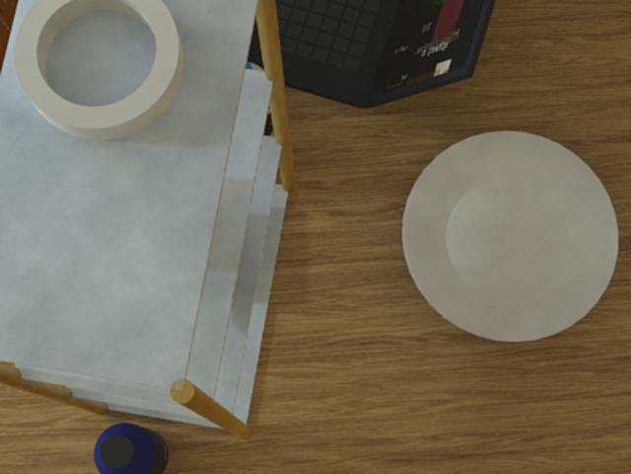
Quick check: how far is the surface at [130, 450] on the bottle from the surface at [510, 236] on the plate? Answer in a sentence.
I get 47.8 centimetres.

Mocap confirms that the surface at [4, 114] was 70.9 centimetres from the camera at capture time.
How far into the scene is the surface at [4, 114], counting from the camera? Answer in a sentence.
You said it's 70.9 centimetres.

